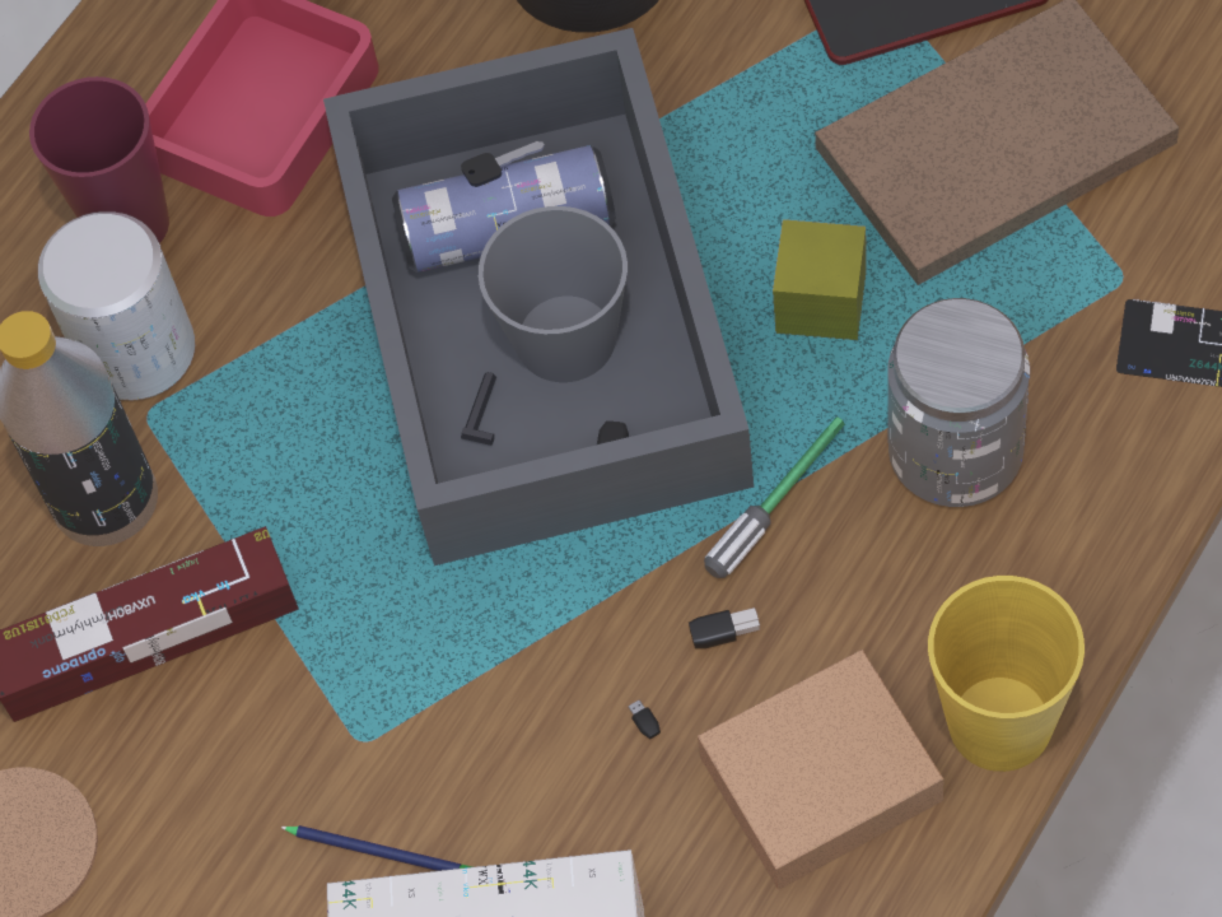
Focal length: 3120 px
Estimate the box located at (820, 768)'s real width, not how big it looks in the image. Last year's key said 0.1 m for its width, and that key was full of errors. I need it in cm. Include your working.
Distance ≈ 178.3 cm
Opposite edges: (734, 815), (906, 721)
Size in the image = √((906 - 734)² + (815 - 721)²) = 196 px
Physical size = distance × size in the image / focal length = 178.3 × 196 / 3120 = 11.2 cm
